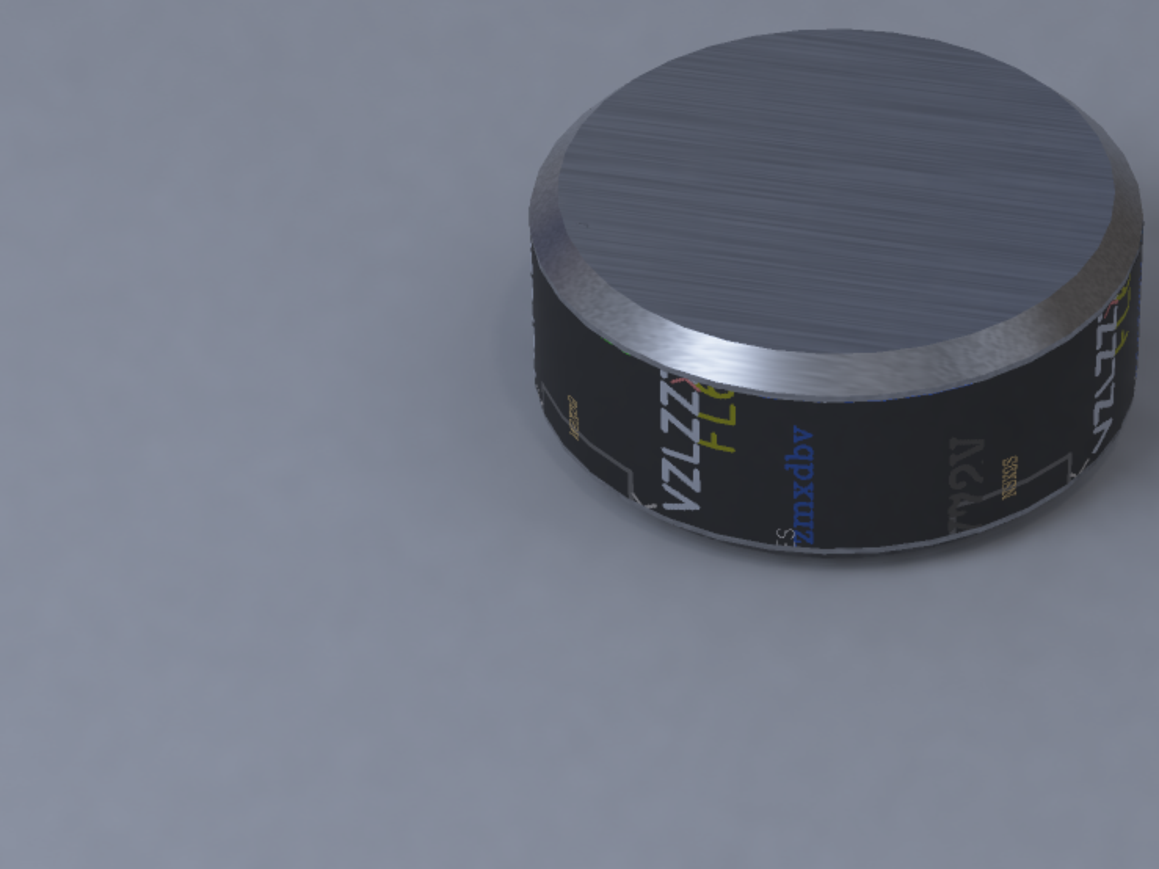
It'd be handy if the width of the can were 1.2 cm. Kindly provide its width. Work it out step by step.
Distance ≈ 81.1 cm
Opposite edges: (532, 293), (1139, 293)
Span in pixels = 1139 − 532 = 607 px
Focal length ≈ 5930 px
Actual span = distance × span in pixels ÷ focal length = 81.1 × 607 ÷ 5930 = 8.3 cm
